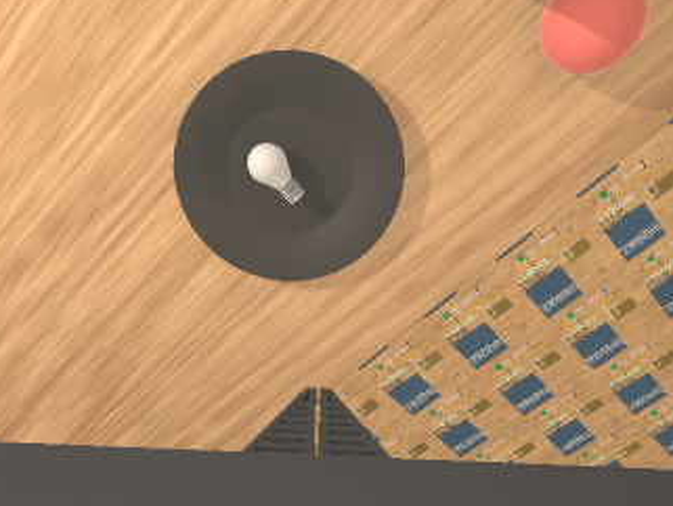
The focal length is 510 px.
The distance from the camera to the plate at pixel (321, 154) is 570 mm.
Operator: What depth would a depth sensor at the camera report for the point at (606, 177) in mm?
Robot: 1796
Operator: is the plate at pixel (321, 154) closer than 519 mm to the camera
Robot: nope
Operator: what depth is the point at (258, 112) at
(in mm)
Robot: 548
